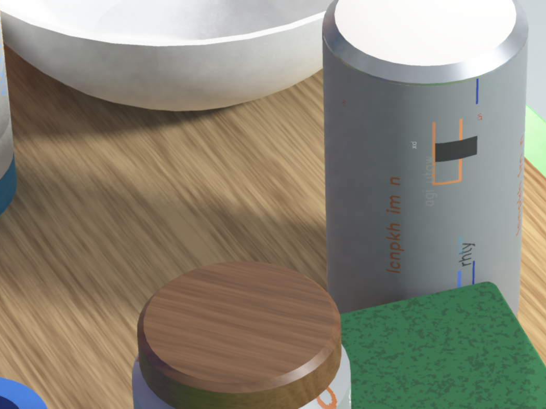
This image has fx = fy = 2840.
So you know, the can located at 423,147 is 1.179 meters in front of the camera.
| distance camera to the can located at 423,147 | 1.179 meters |
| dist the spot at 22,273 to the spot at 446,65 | 0.258 meters |
